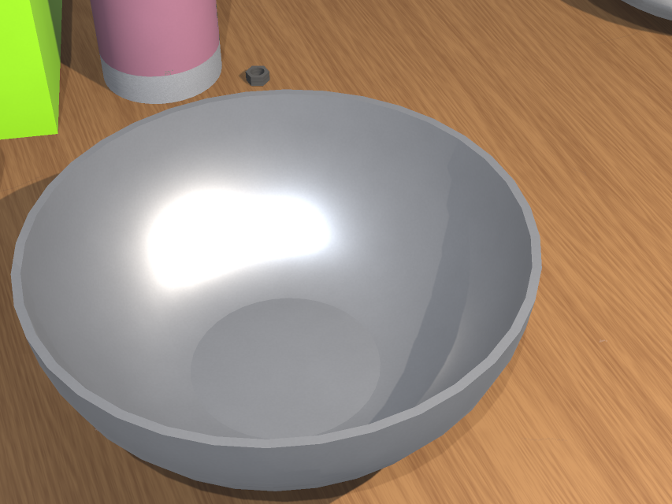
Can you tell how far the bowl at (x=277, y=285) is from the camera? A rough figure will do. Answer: Roughly 18 inches.
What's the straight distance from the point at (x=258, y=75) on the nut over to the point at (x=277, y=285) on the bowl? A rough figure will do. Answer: Roughly 6 inches.
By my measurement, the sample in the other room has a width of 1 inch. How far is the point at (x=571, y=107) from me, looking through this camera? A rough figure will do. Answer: Roughly 21 inches.
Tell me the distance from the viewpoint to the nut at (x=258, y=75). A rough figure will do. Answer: Roughly 22 inches.
